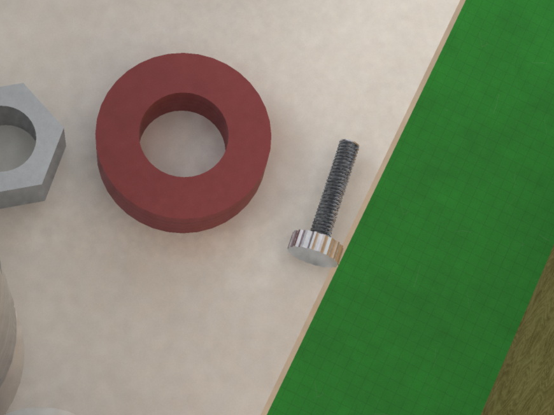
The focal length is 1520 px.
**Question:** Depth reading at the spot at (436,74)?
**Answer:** 127.3 cm

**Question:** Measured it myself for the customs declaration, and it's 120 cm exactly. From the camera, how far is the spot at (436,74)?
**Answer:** 120 cm

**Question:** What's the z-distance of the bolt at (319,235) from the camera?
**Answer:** 50.4 cm

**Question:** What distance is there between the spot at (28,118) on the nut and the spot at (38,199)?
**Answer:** 2.8 cm

